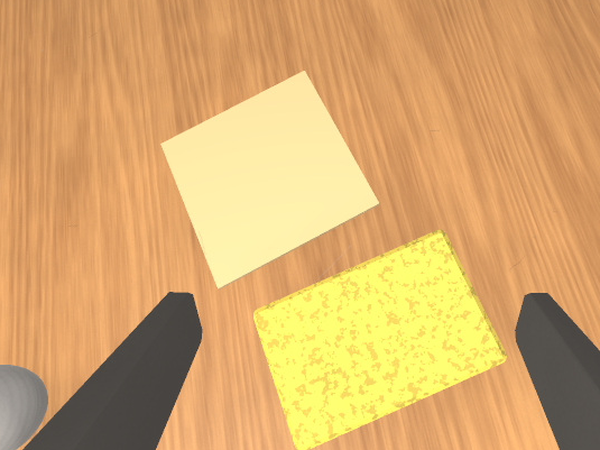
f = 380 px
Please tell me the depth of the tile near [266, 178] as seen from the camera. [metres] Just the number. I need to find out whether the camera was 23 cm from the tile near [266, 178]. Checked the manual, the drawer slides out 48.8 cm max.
0.209
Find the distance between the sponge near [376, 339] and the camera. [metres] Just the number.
0.146
